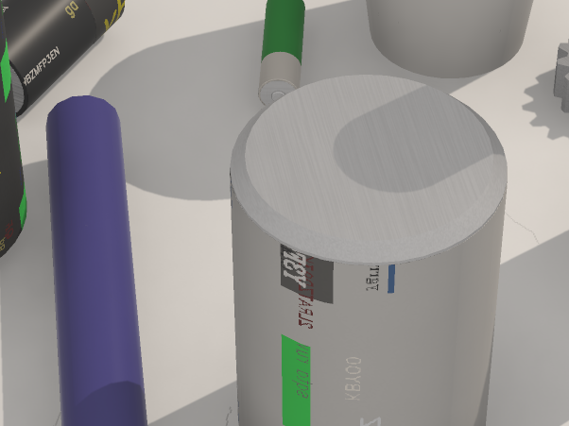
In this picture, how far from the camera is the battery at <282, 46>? The range from the camera to the battery at <282, 46> is 752 mm.
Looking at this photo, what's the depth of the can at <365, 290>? The can at <365, 290> sits 550 mm from the camera.
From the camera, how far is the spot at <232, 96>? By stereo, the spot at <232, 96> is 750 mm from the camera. Measured from the camera, the spot at <232, 96> is 750 mm away.
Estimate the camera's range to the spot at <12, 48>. The spot at <12, 48> is at a depth of 722 mm.
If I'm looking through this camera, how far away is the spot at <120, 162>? Along the camera's viewing axis, the spot at <120, 162> is 698 mm out.
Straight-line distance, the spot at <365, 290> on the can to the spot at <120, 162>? Measured point to point, the spot at <365, 290> on the can and the spot at <120, 162> are 172 mm apart.
